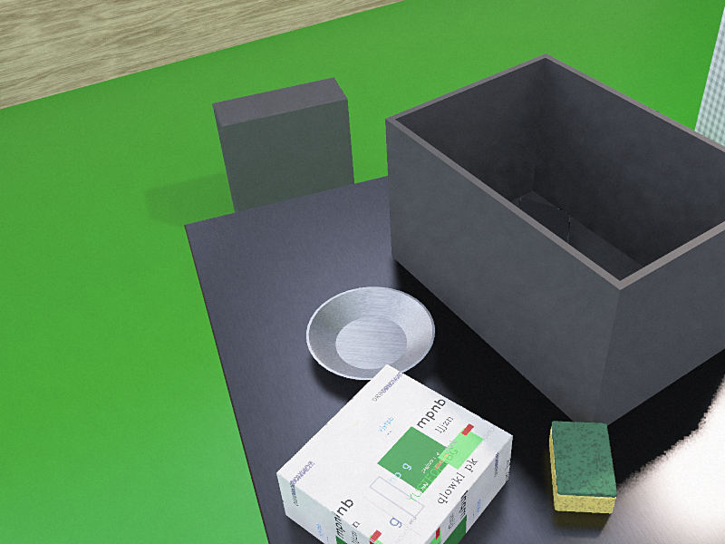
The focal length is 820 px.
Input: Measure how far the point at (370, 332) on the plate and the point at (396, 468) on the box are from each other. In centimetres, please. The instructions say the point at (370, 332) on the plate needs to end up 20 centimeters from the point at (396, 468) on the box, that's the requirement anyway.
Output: Approx. 26.4 cm
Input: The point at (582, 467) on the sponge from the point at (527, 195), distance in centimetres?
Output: Approx. 50.2 cm
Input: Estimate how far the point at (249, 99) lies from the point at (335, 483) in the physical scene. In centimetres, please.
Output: Approx. 187.1 cm
